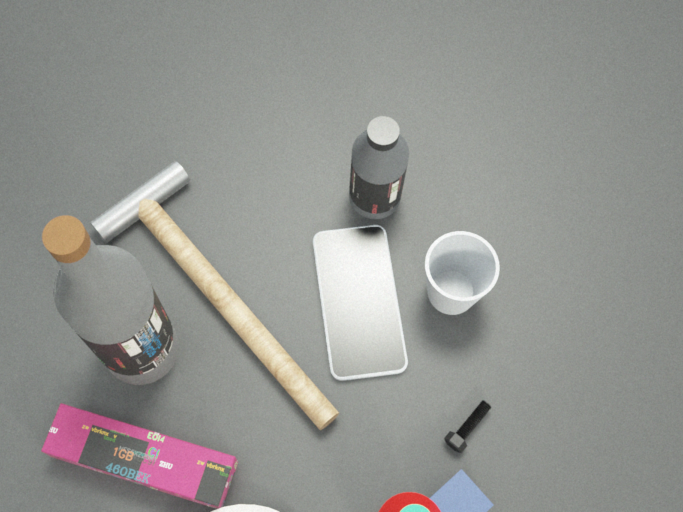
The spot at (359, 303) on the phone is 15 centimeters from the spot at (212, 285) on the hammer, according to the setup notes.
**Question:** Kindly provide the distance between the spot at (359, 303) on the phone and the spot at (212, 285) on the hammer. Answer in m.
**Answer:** It's 0.15 m, as stated.

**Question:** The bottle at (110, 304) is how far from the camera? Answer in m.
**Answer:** The depth is 0.723 m.

